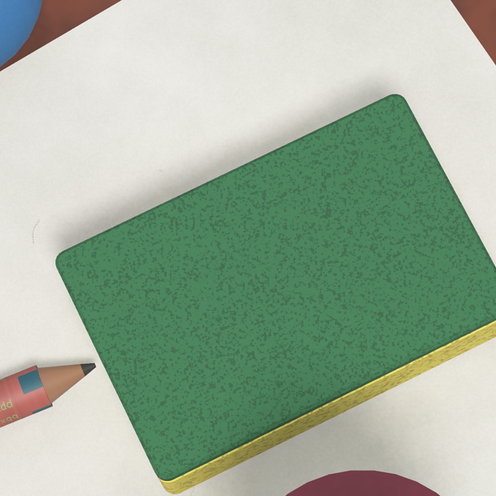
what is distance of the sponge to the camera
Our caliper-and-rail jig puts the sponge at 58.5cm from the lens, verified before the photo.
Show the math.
Depth: about 58.5 cm, as given
There's nothing to calculate: the depth is 58.5 cm.
